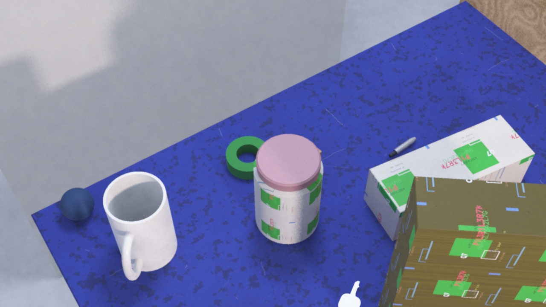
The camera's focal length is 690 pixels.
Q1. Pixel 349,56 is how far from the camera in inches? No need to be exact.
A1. 82 inches.

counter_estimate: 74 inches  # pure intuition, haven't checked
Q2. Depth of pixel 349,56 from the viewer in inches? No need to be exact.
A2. 82 inches.

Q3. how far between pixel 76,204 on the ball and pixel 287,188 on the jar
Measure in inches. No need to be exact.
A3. 11 inches.

